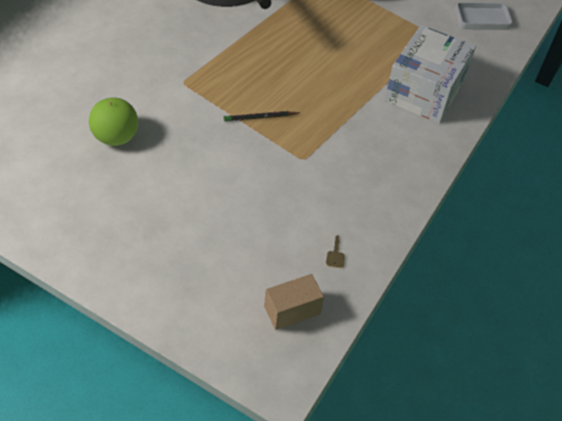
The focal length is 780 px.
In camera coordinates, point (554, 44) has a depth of 94 inches.
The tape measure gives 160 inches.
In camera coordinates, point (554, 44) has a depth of 160 inches.
